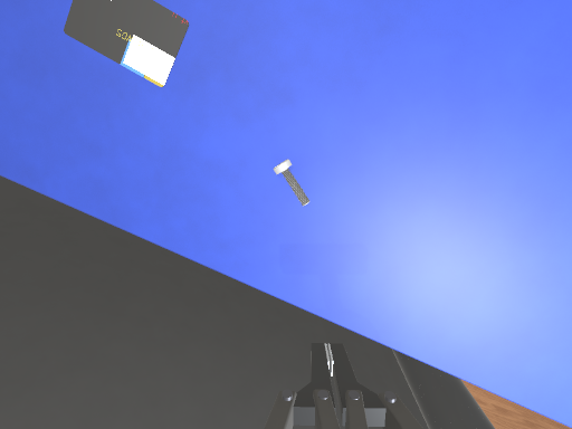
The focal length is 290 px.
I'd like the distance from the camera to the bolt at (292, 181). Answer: 9.4 inches
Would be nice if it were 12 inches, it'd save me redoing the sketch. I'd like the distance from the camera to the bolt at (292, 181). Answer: 9.4 inches
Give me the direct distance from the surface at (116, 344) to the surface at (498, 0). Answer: 28.4 inches
